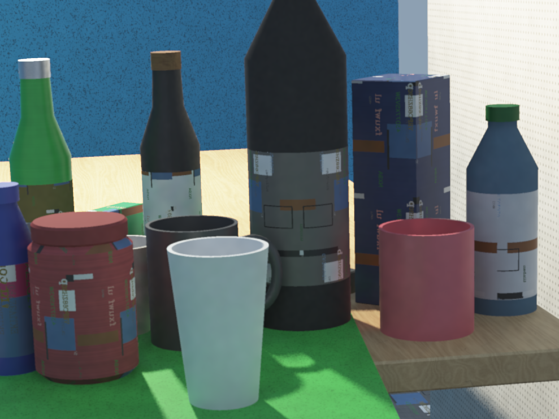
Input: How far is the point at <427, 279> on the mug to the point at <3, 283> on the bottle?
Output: 346 mm.
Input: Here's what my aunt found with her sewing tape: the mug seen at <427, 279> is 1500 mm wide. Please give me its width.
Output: 1500 mm can't be right. It looks like about 79 mm.
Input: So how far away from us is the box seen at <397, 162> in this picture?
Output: 1209 mm.
